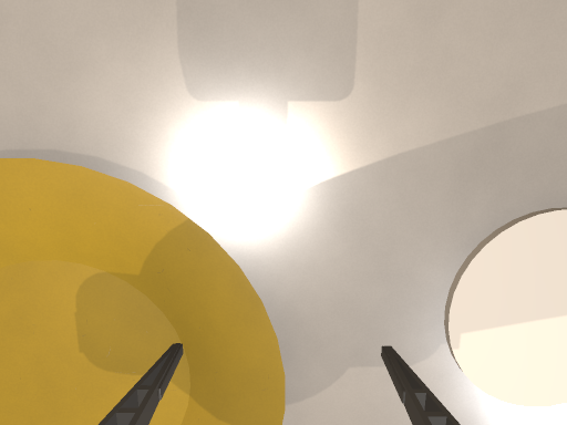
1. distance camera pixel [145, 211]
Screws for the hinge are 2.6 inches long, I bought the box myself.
5.2 inches
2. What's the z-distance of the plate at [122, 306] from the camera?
5.9 inches
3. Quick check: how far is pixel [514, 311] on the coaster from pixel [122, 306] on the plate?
6.7 inches
